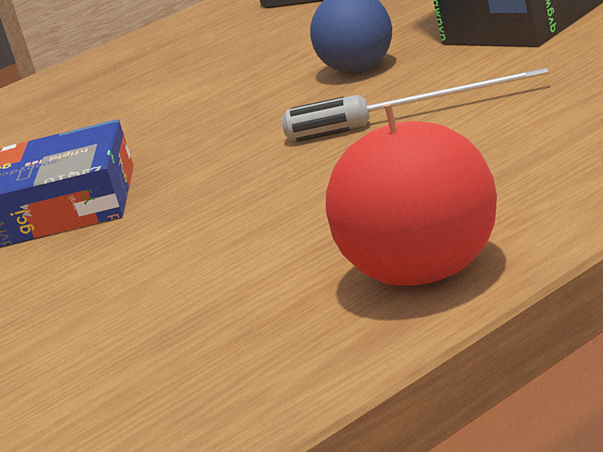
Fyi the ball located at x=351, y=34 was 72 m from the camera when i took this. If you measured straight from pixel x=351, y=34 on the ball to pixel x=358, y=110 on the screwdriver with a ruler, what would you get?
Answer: 7.3 centimeters
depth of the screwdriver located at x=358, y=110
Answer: Around 65.6 centimeters.
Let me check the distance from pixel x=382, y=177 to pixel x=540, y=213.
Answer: approx 8.7 centimeters
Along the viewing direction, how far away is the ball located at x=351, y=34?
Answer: That 72 m doesn't fit this picture. I'd estimate 71.5 centimeters.
